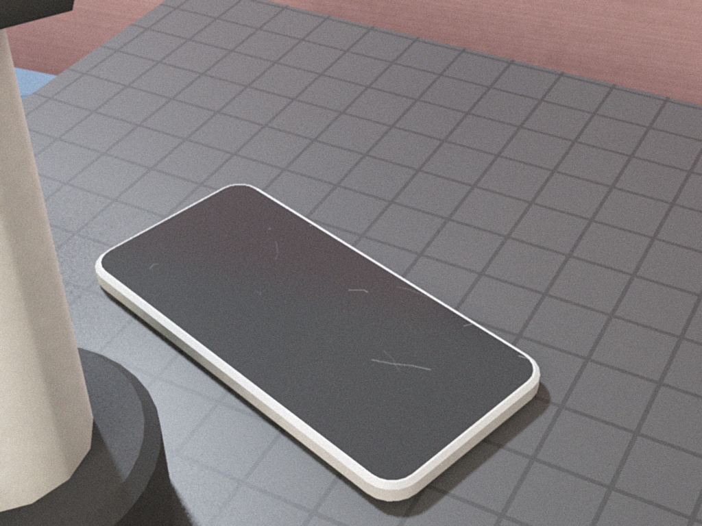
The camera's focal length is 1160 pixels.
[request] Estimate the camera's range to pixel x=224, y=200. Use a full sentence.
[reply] Pixel x=224, y=200 sits 43.5 centimetres from the camera.
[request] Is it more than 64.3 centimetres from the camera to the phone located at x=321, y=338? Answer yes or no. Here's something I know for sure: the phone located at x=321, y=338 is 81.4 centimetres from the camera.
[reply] yes
